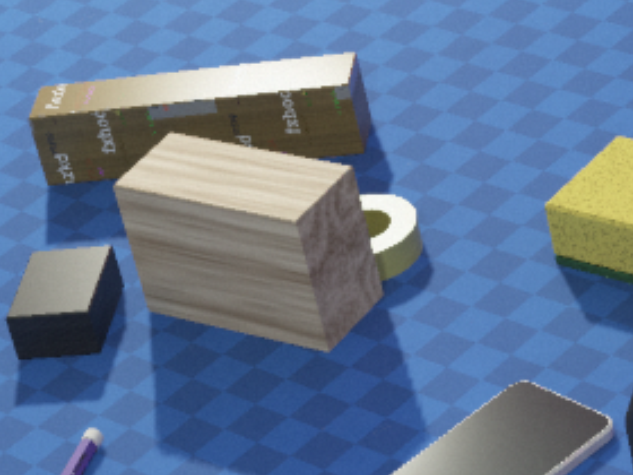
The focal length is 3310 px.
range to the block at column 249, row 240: 5.7 feet
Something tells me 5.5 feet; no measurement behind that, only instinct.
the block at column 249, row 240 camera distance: 5.7 feet
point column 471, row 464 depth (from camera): 5.4 feet
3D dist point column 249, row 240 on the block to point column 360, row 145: 0.6 feet
